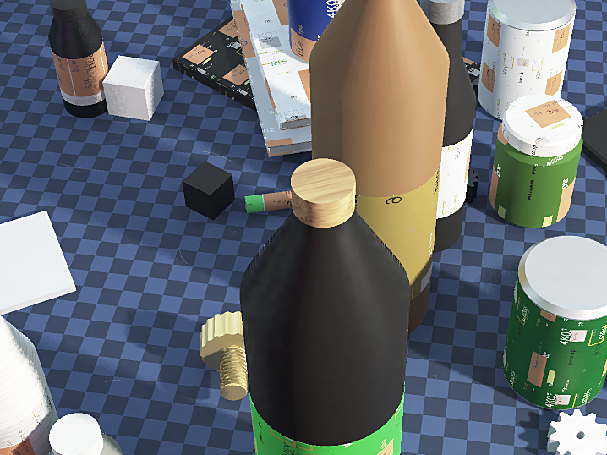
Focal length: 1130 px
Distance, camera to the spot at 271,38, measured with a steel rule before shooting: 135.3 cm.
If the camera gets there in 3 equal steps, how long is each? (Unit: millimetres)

451

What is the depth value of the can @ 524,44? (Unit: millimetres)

1212

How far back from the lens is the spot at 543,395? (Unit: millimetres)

1012

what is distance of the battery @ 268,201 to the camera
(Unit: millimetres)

1200

